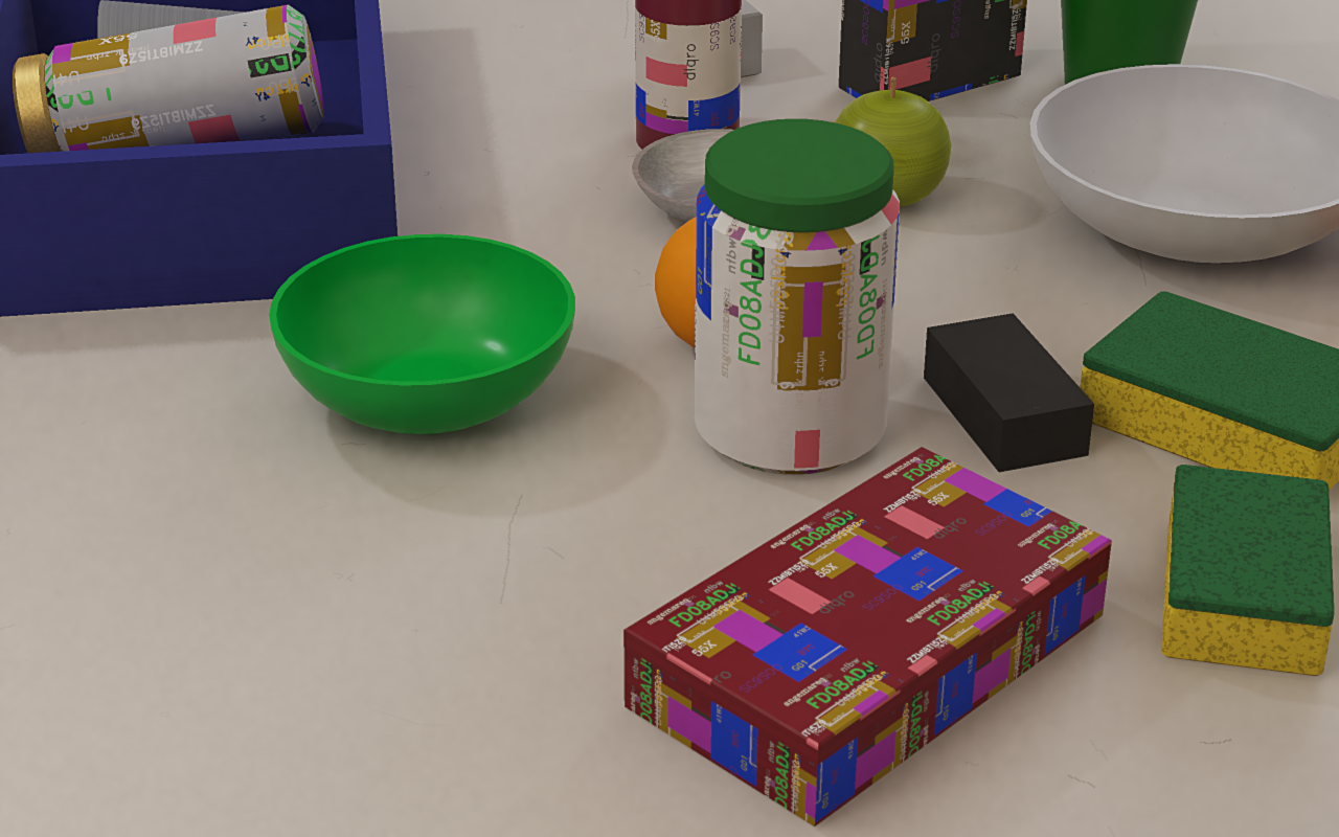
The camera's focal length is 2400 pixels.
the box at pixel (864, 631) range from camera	835 mm
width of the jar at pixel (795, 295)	79 mm
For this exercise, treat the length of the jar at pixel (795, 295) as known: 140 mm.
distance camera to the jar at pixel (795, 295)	914 mm
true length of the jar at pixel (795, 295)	140 mm
